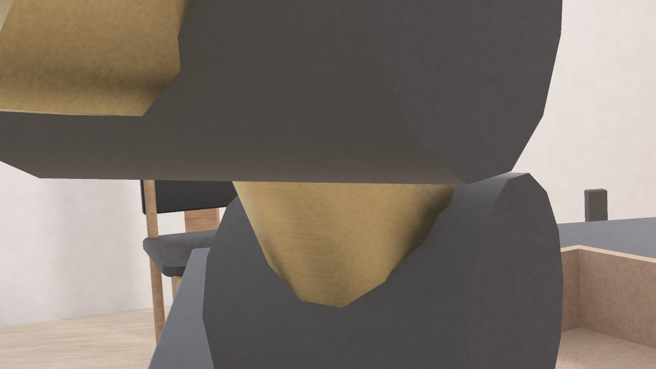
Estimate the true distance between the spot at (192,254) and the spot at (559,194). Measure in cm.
299.5
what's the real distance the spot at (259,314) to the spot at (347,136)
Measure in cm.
20
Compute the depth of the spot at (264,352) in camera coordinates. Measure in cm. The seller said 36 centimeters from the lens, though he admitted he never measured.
34.1
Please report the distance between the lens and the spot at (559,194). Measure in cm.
400.8
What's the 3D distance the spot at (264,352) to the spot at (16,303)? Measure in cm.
320.1
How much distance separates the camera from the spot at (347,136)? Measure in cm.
14.8
